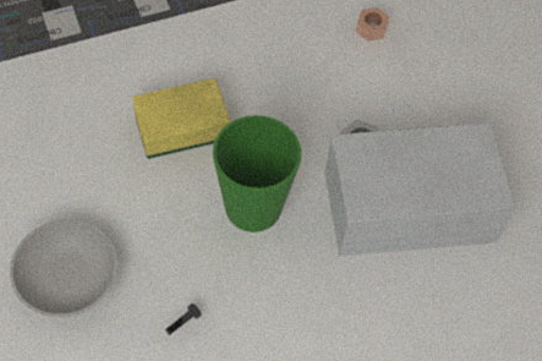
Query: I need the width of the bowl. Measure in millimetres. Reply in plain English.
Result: The bowl measures 99 millimetres across.
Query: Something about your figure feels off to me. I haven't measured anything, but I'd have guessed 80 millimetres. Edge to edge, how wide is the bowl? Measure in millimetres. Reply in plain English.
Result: Edge to edge, the bowl spans 99 millimetres.
